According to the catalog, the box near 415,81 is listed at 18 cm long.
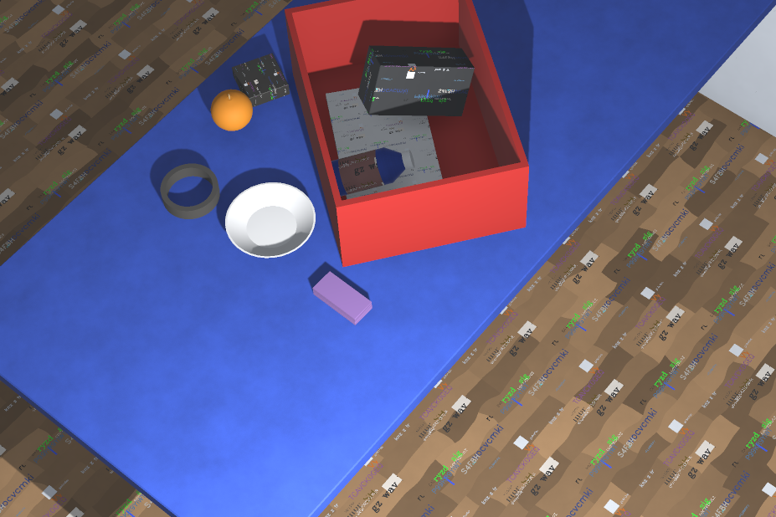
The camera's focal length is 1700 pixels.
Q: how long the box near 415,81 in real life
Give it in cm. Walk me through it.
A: True span ~ 18.0 cm (from the question)
So the length is 18.0 cm.
